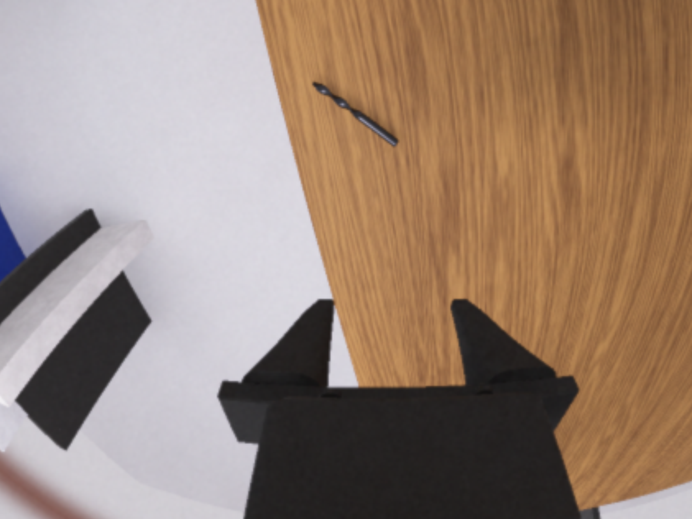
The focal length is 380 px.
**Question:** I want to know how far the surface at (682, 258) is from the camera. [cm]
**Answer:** The surface at (682, 258) sits about 21.3cm away.

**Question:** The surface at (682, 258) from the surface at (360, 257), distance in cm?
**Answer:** Close to 25.9cm.

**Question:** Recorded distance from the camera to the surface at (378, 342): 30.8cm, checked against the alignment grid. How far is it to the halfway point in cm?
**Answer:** Going by the figure you gave, it's 15.4cm.

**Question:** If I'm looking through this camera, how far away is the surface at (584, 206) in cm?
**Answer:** The camera is 21cm from the surface at (584, 206).

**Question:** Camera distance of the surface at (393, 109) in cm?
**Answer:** The depth is 20.1cm.

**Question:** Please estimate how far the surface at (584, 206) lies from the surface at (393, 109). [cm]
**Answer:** 13.9cm

